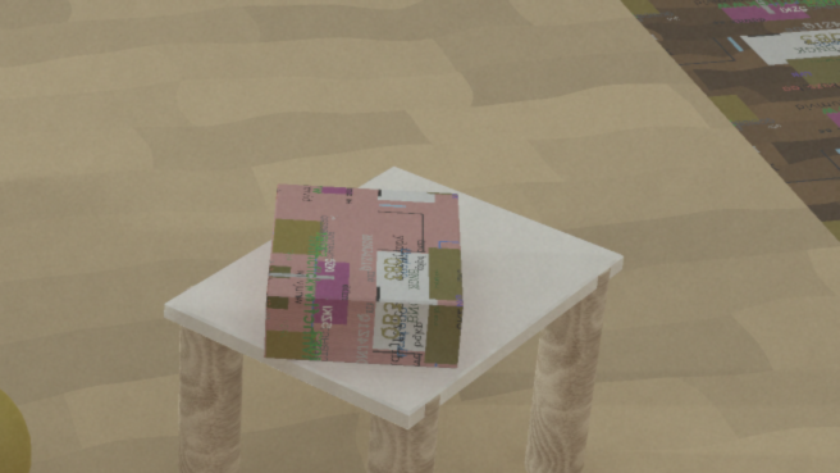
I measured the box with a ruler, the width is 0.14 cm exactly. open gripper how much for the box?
About 7.2 cm, going by the photo. Is 0.14 cm a typo?
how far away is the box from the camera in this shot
About 80 cm.
